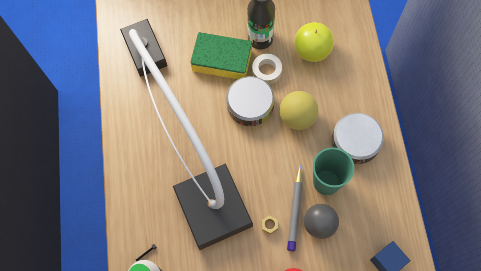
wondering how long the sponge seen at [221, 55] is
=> Approx. 10.3 cm.
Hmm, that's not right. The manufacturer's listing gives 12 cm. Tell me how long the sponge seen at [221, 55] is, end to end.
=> 12 cm.
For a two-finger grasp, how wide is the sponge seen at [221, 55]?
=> Approx. 8.4 cm.
